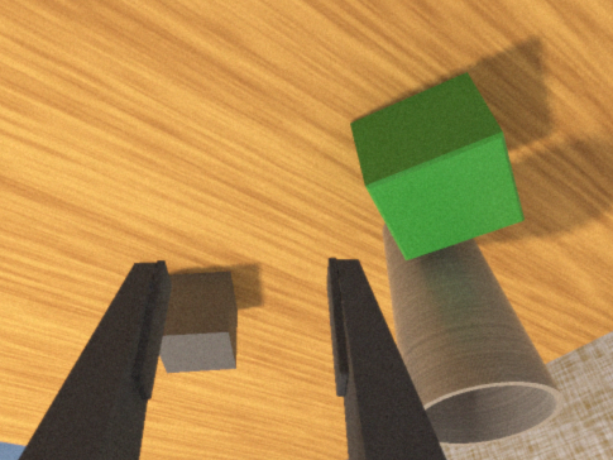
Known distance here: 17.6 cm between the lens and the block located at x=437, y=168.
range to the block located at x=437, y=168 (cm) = 17.6
